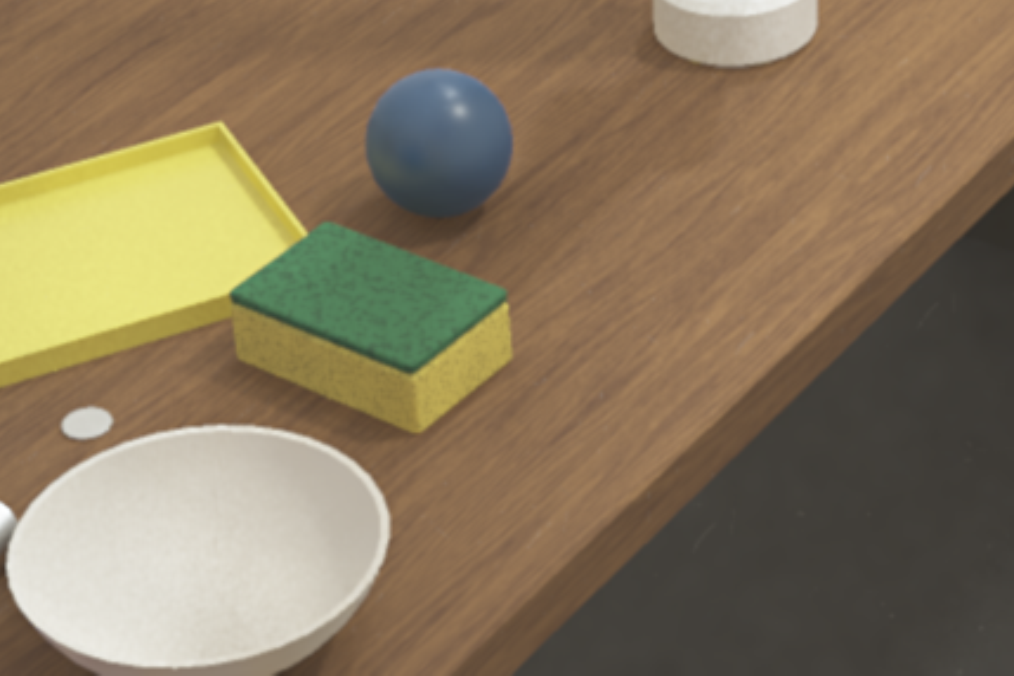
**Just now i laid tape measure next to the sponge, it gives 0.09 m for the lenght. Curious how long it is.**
0.09 m.

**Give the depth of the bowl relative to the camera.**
About 1.08 m.

